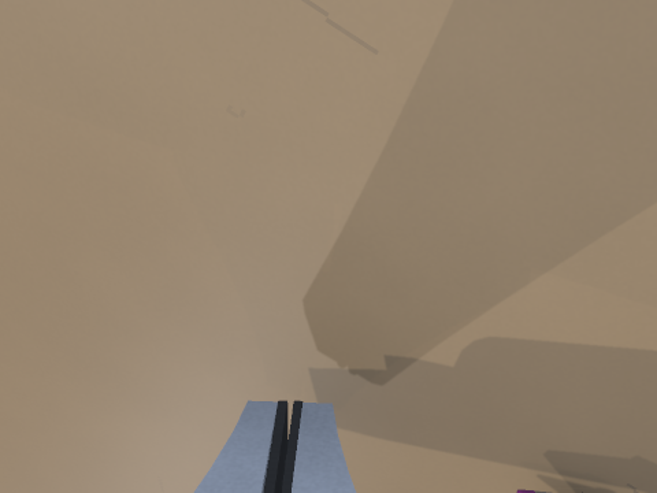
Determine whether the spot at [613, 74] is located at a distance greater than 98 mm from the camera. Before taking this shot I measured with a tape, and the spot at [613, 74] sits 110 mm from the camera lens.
Yes
